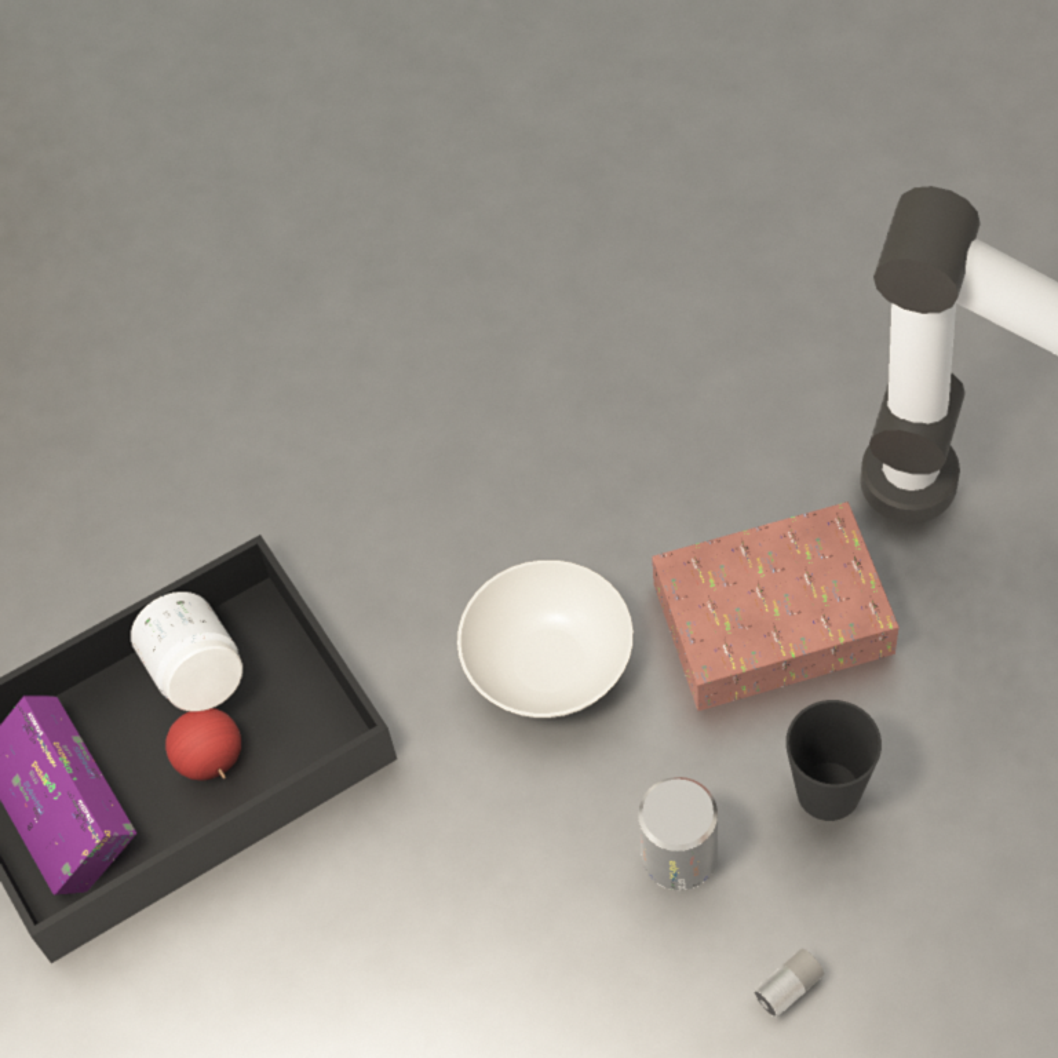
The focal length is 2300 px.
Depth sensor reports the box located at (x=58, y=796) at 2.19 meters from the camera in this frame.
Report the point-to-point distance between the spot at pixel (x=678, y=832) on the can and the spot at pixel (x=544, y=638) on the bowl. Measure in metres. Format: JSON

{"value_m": 0.31}

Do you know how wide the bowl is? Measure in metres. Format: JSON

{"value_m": 0.17}

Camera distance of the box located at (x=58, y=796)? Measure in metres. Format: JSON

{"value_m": 2.19}

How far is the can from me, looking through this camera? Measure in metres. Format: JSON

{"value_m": 2.13}

